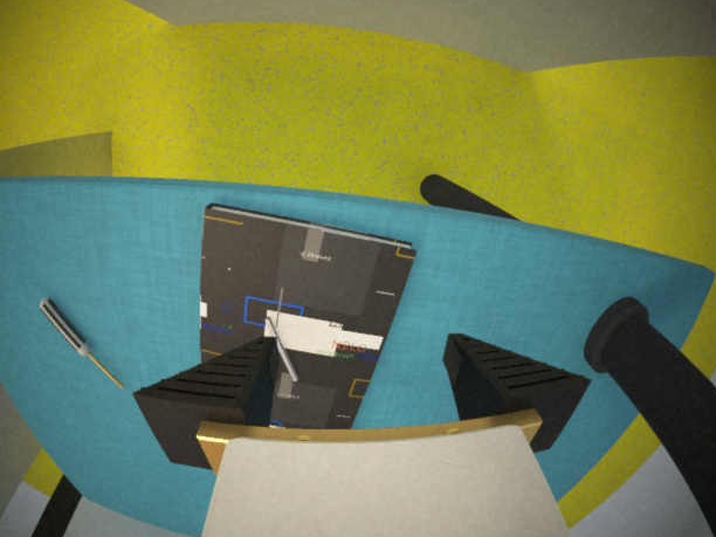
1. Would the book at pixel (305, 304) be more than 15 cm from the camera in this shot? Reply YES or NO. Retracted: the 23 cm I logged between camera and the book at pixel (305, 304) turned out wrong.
YES.
